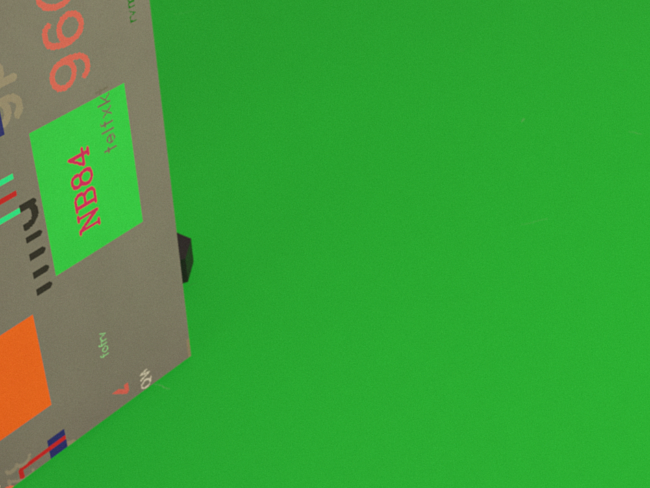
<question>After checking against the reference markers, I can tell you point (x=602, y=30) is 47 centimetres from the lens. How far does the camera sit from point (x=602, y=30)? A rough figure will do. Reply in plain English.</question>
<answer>It's 47 centimetres.</answer>
